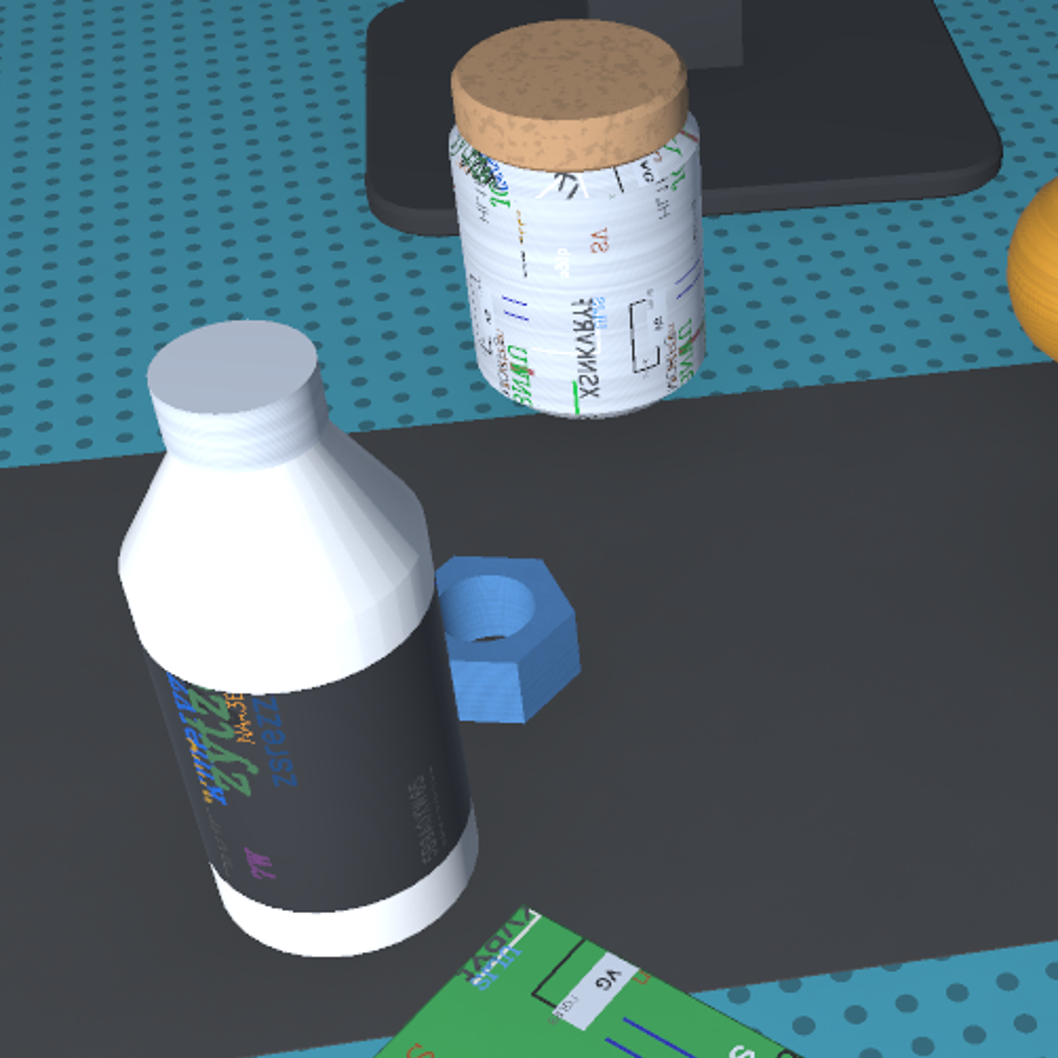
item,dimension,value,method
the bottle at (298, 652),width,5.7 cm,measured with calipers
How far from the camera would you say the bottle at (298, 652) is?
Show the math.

Real span ~ 5.7 cm (given)
Edge pixels: (151, 680), (438, 593)
Span in the image = sqrt((438 - 151)**2 + (680 - 593)**2) = 300 px
Focal length ~ 1900 px
Depth = focal length * real span / span in the image = 1900 * 5.7 / 300 = 36.1 cm
